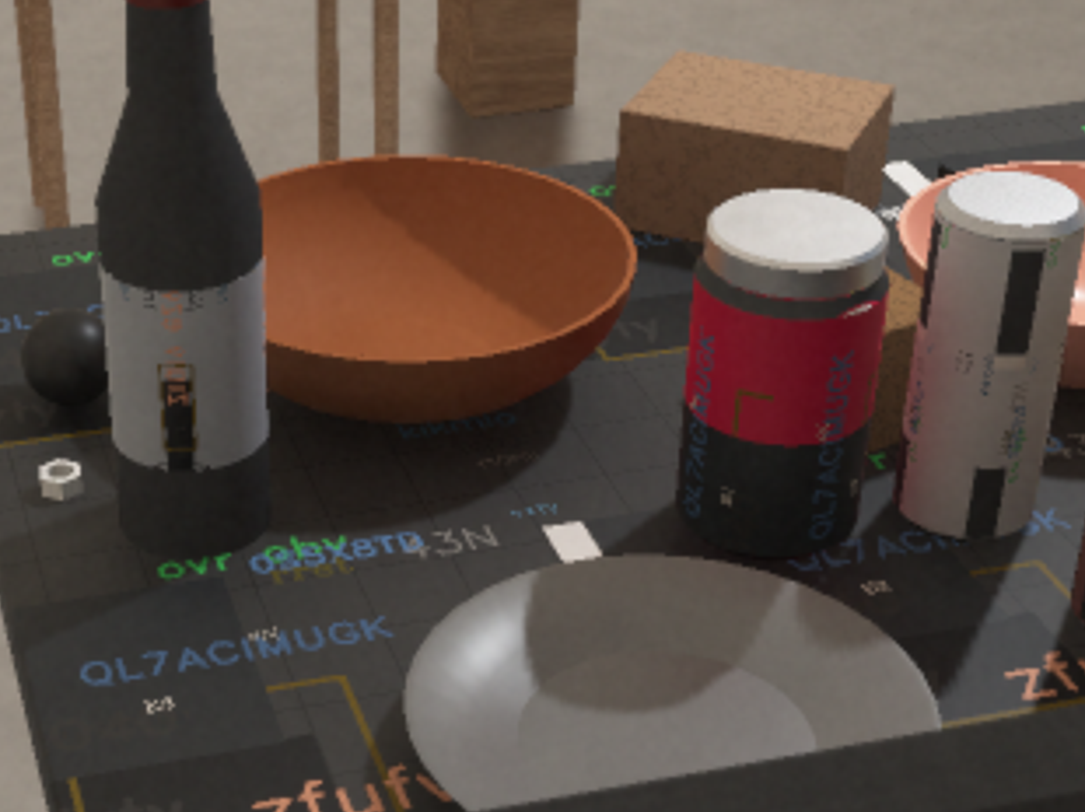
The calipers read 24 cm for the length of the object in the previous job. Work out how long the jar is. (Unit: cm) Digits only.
13.7
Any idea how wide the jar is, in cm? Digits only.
6.7
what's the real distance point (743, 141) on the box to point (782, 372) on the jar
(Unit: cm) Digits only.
26.9
